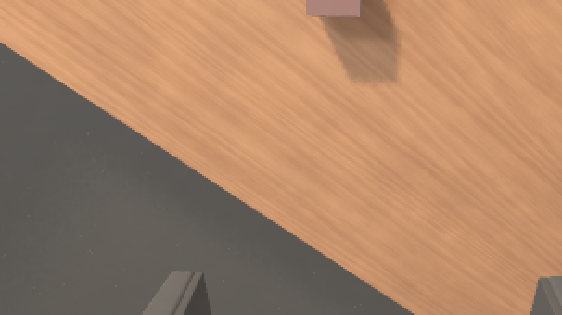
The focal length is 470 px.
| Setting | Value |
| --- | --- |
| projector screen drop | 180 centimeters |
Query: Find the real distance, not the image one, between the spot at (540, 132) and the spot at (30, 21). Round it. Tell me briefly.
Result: Estimated: 46 centimeters.
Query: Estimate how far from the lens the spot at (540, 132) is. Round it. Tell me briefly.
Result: 40 centimeters, roughly.
